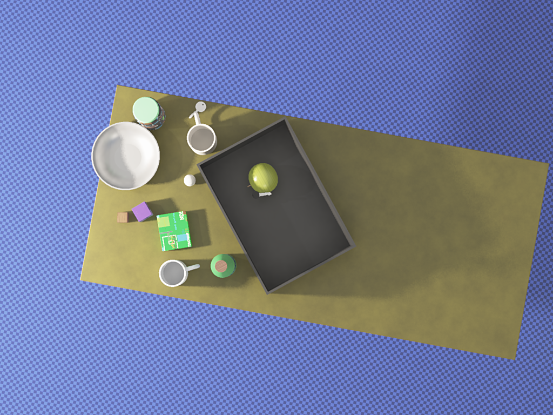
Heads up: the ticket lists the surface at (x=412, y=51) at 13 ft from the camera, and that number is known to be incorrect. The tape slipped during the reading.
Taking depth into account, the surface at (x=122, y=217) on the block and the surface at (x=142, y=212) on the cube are 0.2 ft apart.
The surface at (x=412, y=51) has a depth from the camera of 12.7 ft.
